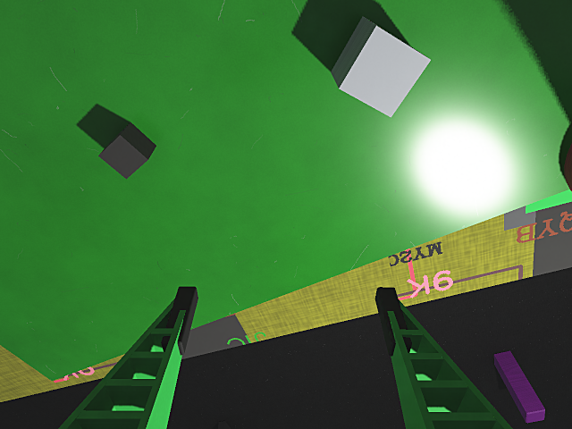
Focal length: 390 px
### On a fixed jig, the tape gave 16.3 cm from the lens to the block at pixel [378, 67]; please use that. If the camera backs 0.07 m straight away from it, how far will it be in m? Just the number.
0.233

